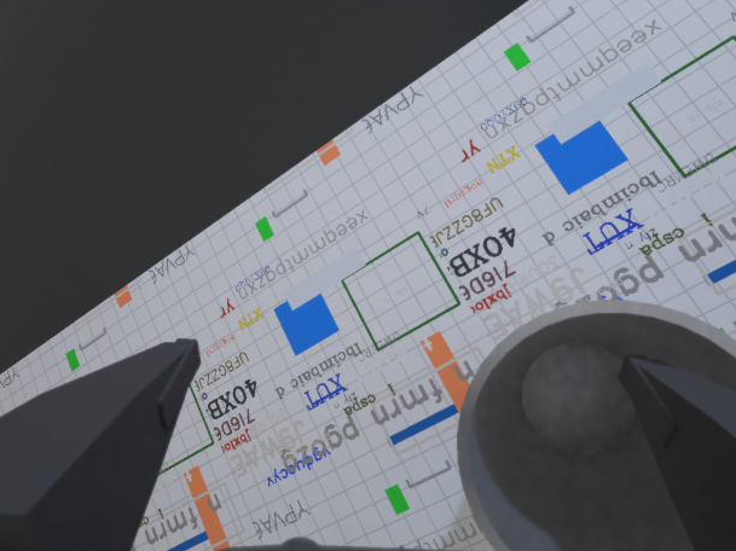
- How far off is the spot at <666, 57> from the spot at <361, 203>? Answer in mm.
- ~147 millimetres
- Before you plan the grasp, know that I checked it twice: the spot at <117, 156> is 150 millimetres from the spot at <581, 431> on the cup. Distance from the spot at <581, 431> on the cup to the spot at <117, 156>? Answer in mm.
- 150 millimetres
